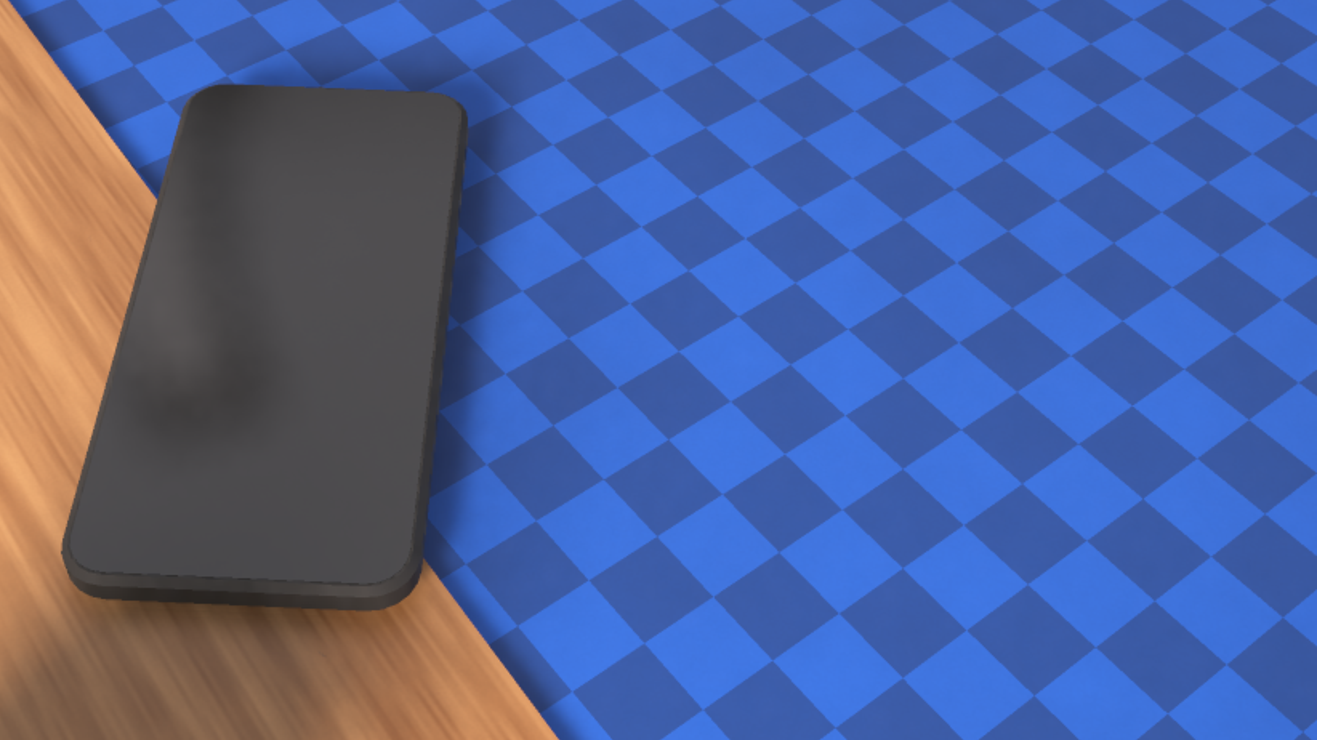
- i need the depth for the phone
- 34.8 centimetres.
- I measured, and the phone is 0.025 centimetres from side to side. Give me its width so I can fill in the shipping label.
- Roughly 7 centimetres. The 0.025 centimetres figure must have the wrong number or unit.
